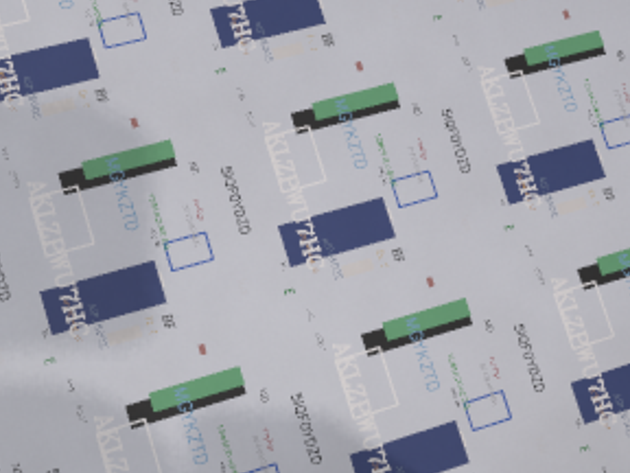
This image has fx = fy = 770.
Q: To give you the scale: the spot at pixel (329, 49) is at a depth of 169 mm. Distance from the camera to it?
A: That's 169 mm.
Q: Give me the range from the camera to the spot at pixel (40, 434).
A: Depth: 144 mm.
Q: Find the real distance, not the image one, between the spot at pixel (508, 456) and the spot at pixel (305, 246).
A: 59 mm
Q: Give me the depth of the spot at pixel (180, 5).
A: Depth: 169 mm.
